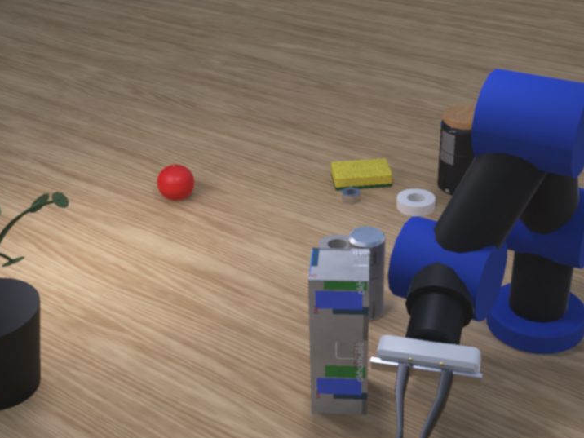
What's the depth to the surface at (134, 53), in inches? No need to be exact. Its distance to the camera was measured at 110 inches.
The z-distance from the camera to the surface at (134, 53) is 110 inches.

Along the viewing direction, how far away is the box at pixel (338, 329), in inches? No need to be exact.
Relative to the camera, the box at pixel (338, 329) sits at a depth of 49 inches.

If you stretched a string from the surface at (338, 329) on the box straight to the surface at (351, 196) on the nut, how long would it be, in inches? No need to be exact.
Between the surface at (338, 329) on the box and the surface at (351, 196) on the nut, the distance is 26 inches.

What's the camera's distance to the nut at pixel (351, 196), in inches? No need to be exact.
The depth of the nut at pixel (351, 196) is 74 inches.

